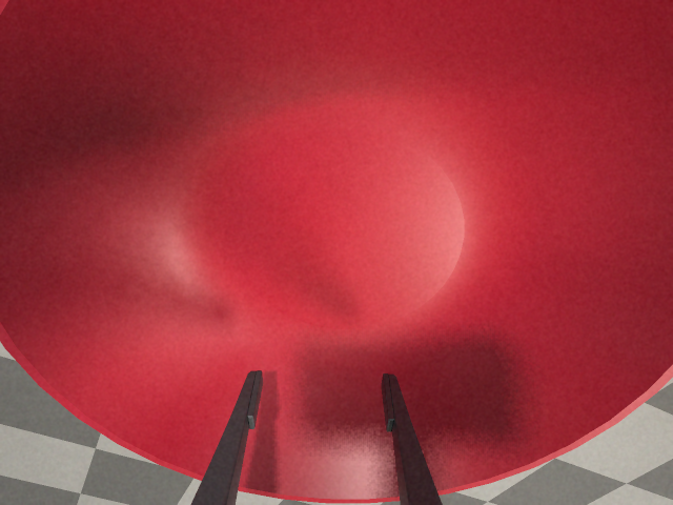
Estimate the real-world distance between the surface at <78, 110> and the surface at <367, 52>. 6 centimetres
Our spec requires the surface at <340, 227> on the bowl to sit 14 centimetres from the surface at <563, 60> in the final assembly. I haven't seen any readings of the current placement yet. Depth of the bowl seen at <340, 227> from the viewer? 11.4 centimetres
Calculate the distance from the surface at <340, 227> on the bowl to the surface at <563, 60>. 6.5 centimetres
